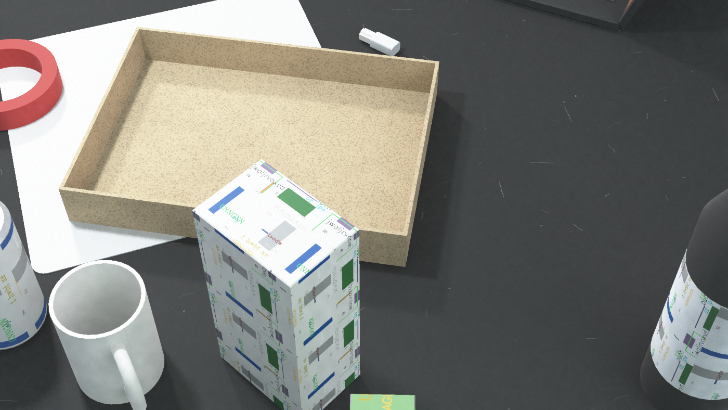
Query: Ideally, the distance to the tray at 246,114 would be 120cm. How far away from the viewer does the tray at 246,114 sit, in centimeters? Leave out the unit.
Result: 99.3
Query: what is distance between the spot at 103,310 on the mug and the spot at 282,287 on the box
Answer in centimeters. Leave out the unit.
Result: 22.3
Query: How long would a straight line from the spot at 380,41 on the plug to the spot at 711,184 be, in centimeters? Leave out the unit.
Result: 35.1
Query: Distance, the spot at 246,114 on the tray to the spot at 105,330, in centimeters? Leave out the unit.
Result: 26.6
